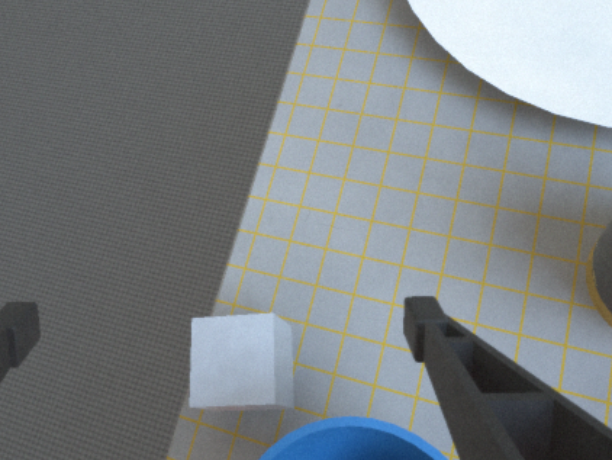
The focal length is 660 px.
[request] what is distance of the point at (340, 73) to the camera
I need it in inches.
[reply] Maybe 14.2 inches.
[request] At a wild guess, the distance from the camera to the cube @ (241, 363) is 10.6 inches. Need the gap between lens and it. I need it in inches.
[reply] Somewhere near 11.2 inches.
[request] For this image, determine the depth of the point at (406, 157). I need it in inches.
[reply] 13.3 inches from the camera.
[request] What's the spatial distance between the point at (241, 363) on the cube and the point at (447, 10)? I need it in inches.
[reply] It's about 8.1 inches.
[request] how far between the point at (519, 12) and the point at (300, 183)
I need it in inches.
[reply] They're about 5.8 inches apart.
